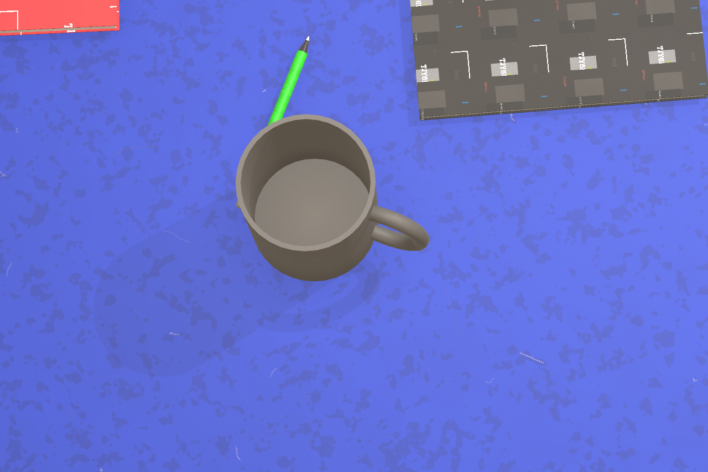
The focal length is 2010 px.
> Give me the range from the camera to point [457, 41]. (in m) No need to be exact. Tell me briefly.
Its depth is about 1.3 m.
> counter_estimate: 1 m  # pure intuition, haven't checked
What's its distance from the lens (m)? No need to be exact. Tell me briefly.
Depth: 1.3 m.
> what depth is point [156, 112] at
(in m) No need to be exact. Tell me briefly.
1.3 m or so.
